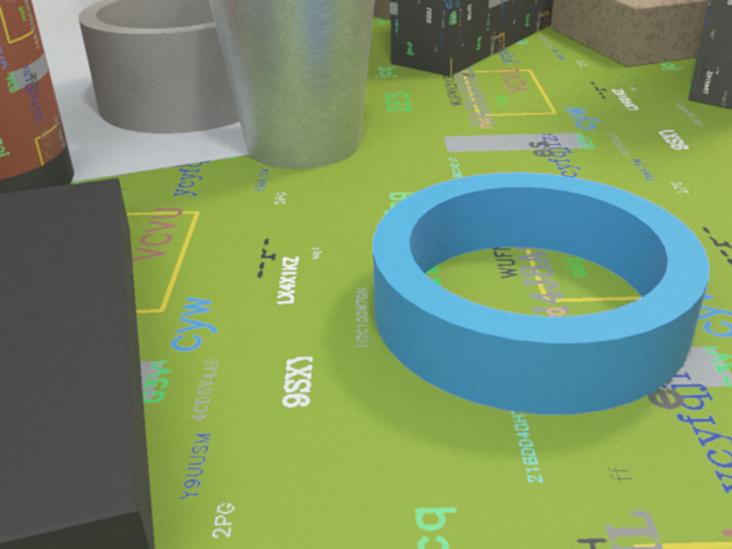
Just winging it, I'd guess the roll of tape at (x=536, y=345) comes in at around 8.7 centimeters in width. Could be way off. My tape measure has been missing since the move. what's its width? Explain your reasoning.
Depth ≈ 21.9 cm
Endpoints: (374, 293), (703, 293)
Size in the image = 703 − 374 = 329 px
Focal length ≈ 770 px
Actual size = depth × size in the image ÷ focal length = 21.9 × 329 ÷ 770 = 9.4 cm
